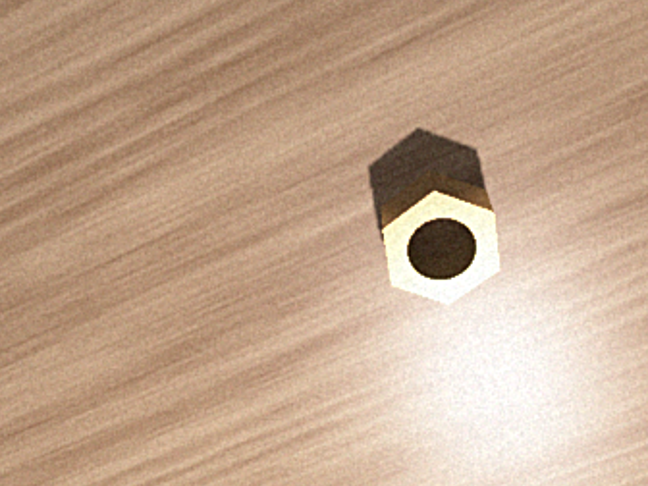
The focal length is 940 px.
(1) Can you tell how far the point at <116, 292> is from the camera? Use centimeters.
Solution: Roughly 24.1 cm
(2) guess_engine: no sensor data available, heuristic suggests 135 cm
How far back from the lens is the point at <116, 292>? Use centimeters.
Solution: Roughly 24.1 cm
